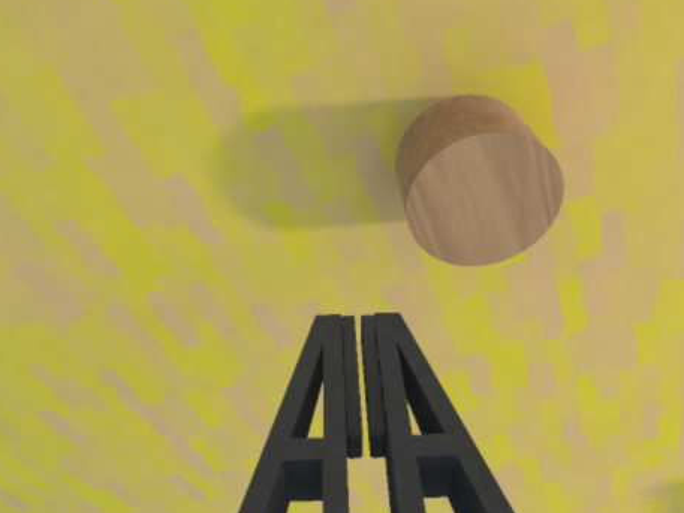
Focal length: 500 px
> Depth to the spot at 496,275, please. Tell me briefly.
It's 7 inches away.
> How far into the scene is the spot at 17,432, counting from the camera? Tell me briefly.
Its depth is about 8.9 inches.
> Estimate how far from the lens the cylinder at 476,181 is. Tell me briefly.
That's 4.9 inches.
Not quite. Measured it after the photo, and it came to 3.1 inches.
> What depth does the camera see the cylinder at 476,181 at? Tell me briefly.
The stated value is 3.1 inches.
